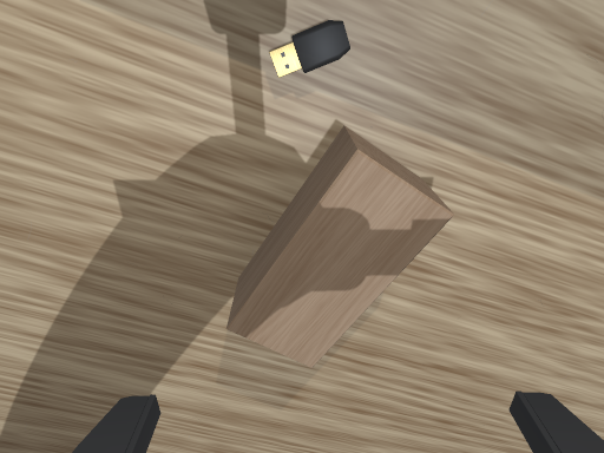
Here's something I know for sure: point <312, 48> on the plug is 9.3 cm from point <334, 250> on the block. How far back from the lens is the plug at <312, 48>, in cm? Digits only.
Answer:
16.5
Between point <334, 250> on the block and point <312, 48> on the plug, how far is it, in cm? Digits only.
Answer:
9.3
